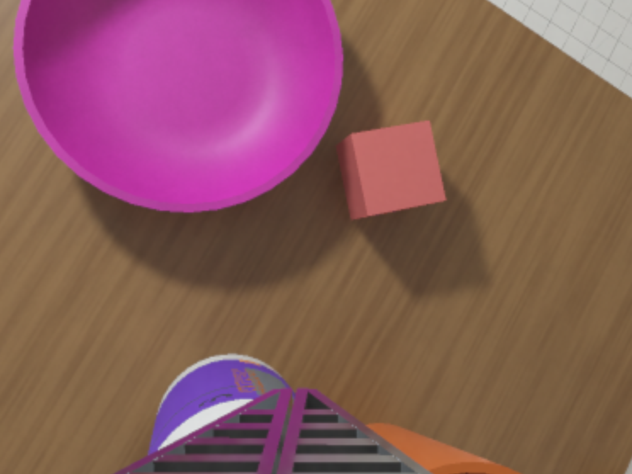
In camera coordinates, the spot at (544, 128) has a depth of 0.336 m.
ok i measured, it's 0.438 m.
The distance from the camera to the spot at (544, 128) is 0.438 m.
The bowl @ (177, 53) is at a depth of 0.401 m.
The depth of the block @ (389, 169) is 0.38 m.
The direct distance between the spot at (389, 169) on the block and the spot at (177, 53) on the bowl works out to 0.126 m.
